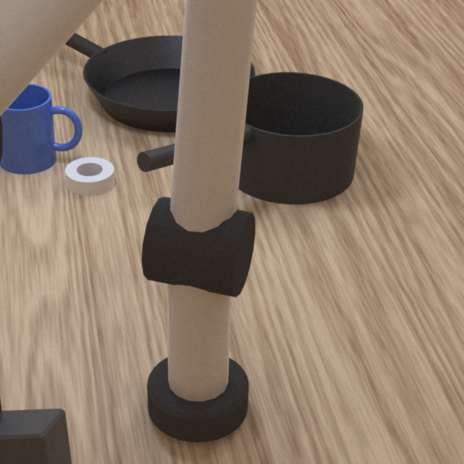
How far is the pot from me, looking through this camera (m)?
1.188 m.
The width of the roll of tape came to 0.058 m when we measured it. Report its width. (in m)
0.058 m.
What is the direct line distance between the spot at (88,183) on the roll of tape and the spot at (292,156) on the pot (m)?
0.247 m.
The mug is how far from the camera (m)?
1.241 m.
